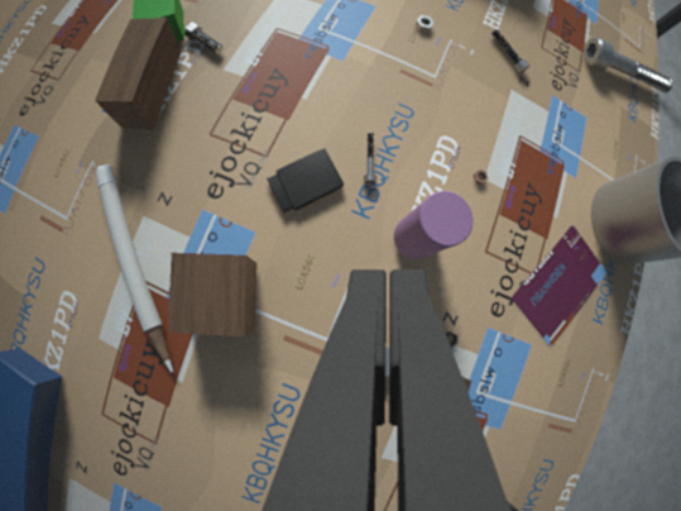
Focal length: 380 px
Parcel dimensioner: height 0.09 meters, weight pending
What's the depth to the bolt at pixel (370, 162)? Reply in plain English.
The bolt at pixel (370, 162) sits 0.252 meters from the camera.
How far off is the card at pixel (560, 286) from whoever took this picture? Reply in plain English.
The camera depth at the card at pixel (560, 286) is 0.261 meters.
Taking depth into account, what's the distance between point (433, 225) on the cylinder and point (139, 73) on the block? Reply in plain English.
A straight line from point (433, 225) on the cylinder to point (139, 73) on the block would be 0.208 meters long.
